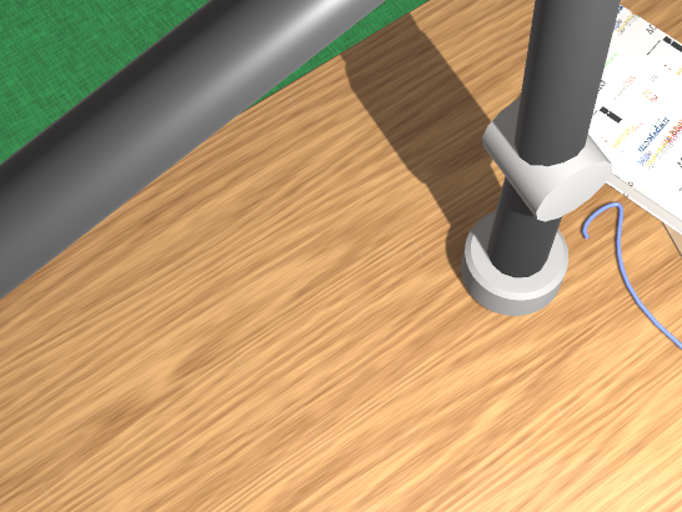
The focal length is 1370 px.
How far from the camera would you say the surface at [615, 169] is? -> 105.3 centimetres.
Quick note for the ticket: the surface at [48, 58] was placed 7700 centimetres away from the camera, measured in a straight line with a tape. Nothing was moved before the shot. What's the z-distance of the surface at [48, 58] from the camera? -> It looks closer to 211.2 centimetres, so I'd double-check that 7700 centimetres.
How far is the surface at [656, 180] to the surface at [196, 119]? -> 57.4 centimetres.
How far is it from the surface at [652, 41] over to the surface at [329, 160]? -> 28.3 centimetres.
